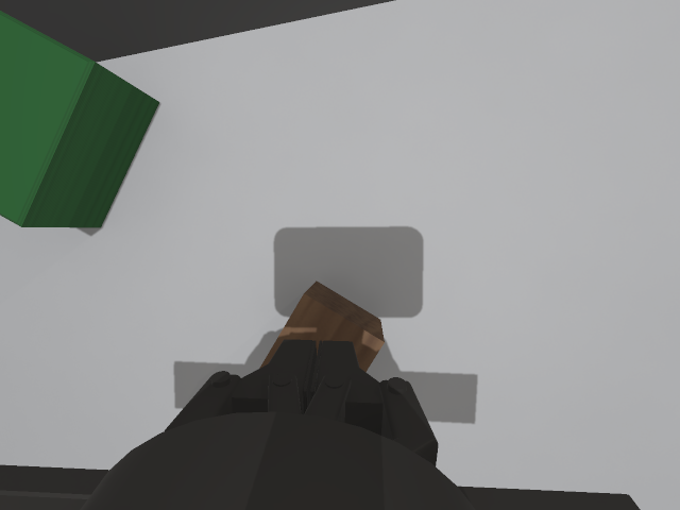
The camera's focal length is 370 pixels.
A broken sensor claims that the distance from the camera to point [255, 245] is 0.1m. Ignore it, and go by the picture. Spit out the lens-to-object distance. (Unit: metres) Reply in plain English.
The camera is 0.158m from point [255, 245].

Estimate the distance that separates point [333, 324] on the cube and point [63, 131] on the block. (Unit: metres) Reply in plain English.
My estimate is 0.11m.

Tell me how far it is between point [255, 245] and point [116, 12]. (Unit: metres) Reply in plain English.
0.116m

